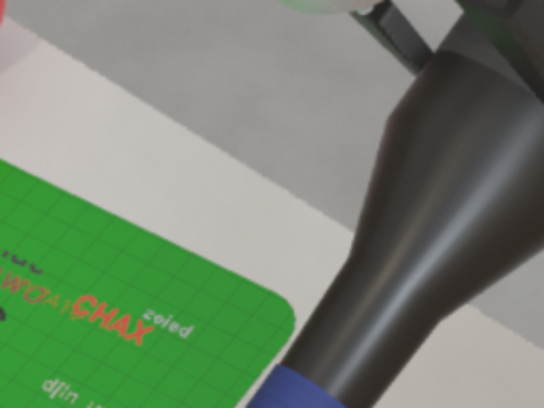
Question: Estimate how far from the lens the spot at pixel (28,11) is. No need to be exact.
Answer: Roughly 213 cm

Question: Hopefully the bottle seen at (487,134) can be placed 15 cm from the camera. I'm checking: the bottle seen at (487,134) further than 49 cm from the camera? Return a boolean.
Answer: True

